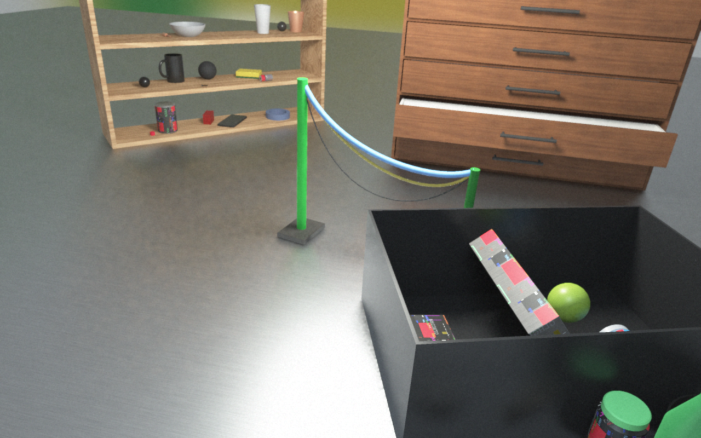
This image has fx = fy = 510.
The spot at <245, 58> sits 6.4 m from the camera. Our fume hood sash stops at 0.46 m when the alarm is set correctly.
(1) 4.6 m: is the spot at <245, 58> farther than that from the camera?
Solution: Yes
